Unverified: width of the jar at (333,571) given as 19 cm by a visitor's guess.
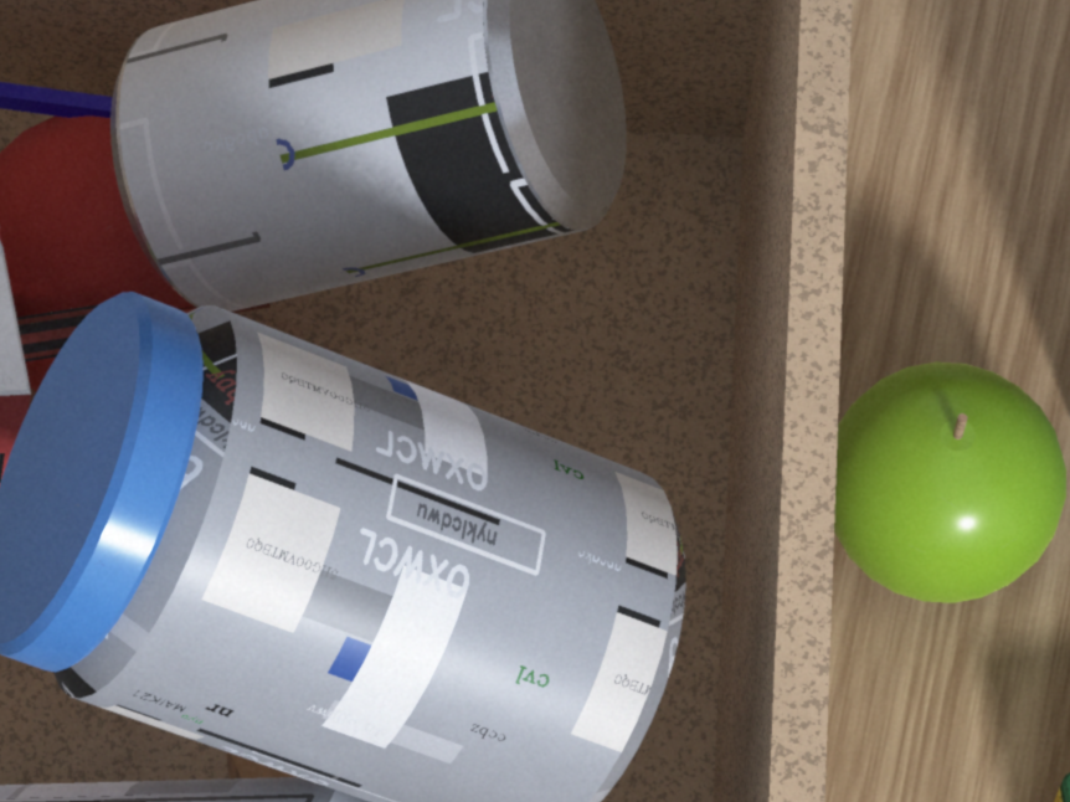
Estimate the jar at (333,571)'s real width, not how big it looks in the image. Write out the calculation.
Depth ≈ 93.3 cm
Edges: (262, 763), (410, 383)
Size in pixels = √((410 − 262)² + (763 − 383)²) = 408 px
Focal length ≈ 4320 px
Physical size = depth × size in pixels / focal length = 93.3 × 408 / 4320 = 8.8 cm
